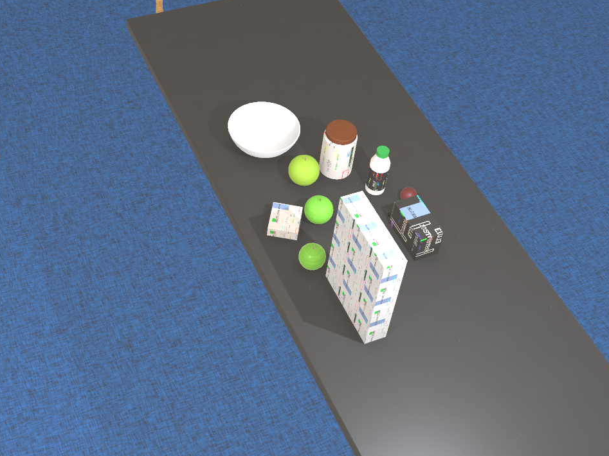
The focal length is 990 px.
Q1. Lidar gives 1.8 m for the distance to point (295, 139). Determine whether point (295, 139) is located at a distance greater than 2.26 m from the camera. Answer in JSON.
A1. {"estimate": false}

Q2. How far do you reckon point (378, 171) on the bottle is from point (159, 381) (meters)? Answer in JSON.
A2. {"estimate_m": 0.82}

